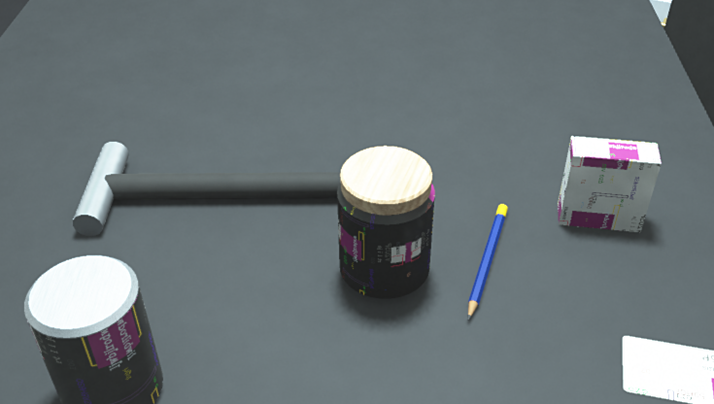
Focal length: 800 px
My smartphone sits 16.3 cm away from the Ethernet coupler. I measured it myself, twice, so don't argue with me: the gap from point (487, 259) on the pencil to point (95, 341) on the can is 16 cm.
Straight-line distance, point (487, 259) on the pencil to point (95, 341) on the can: 16 cm.
